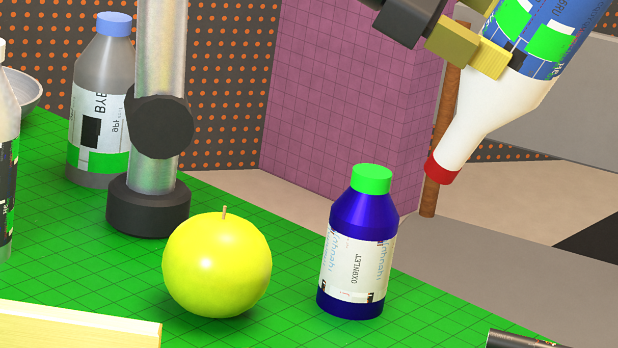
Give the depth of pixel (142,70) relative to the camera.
113 centimetres.
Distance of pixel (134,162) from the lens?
116 centimetres.
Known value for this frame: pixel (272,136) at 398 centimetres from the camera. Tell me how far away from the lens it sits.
398 centimetres.
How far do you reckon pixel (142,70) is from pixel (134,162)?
8 centimetres.
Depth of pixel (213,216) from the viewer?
109 centimetres.
